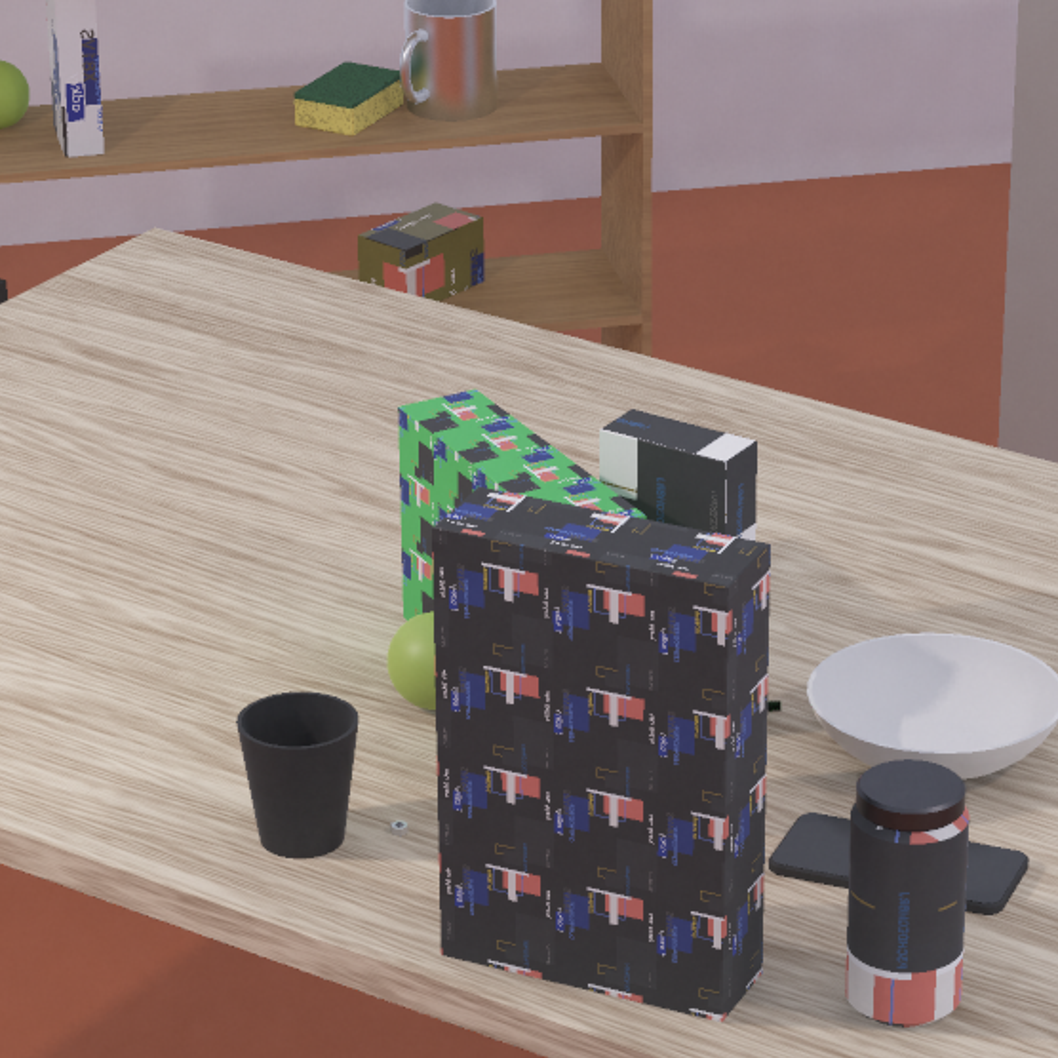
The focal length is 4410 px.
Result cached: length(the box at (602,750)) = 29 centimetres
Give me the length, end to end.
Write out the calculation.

Actual size ≈ 29.0 cm (from the question)
No estimate is needed, so the answer is 29.0 cm.
